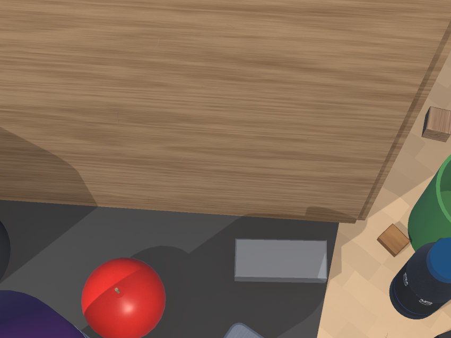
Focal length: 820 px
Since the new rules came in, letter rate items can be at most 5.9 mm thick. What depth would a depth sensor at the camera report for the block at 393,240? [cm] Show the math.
Physical size ~ 2.1 cm
Edge pixels: (384, 231), (402, 249)
Size in the image = sqrt((402 - 384)**2 + (249 - 231)**2) = 25 px
Distance = focal length * physical size / size in the image = 820 * 2.1 / 25 = 68.9 cm
